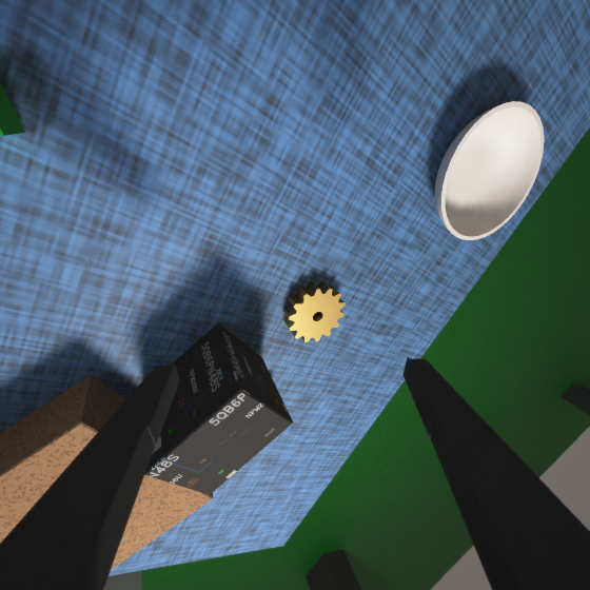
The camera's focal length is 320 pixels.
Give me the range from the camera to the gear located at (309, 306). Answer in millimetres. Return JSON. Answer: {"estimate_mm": 225}
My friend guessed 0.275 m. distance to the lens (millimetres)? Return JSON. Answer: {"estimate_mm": 225}
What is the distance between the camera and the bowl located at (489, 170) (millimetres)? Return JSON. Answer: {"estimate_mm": 242}
